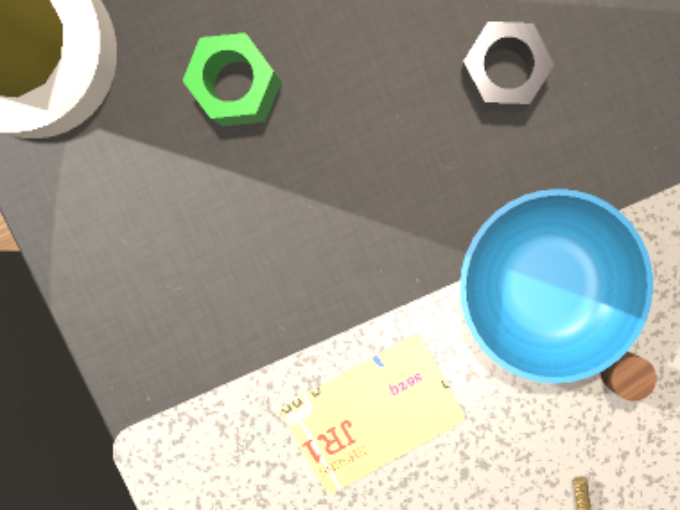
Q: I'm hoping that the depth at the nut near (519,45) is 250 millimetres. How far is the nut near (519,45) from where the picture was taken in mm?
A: 329 millimetres
